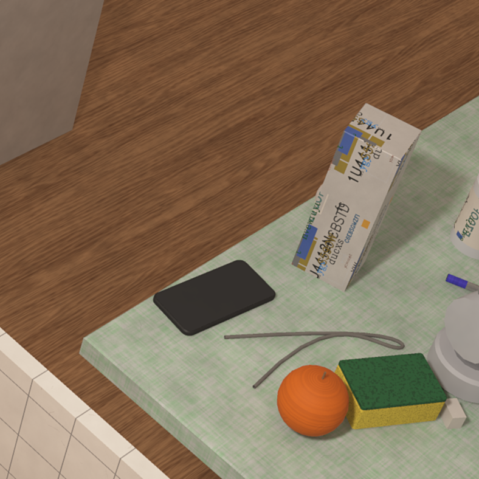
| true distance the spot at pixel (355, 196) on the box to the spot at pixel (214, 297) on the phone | 20 cm. |
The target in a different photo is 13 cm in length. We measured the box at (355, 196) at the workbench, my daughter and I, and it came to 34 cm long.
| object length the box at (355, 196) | 34 cm. |
